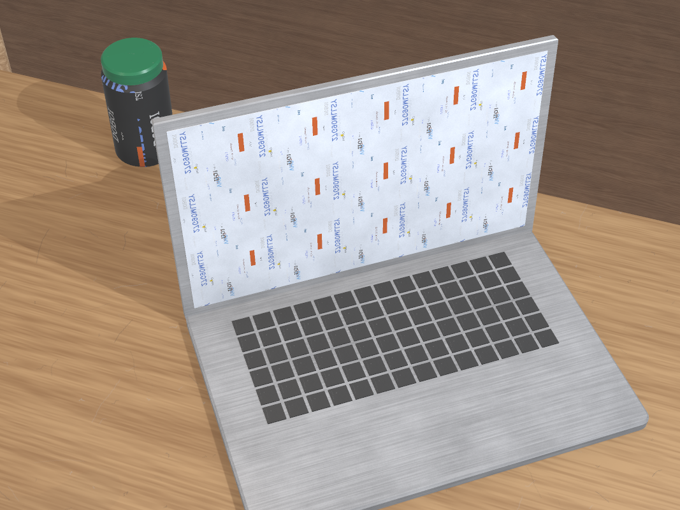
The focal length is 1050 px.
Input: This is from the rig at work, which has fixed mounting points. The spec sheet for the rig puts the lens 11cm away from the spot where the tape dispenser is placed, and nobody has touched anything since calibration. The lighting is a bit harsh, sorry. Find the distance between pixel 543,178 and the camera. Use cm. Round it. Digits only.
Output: 217
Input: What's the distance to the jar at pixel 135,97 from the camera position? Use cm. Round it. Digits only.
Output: 99
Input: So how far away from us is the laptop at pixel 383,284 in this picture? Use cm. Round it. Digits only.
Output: 95
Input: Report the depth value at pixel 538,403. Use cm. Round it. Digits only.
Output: 87
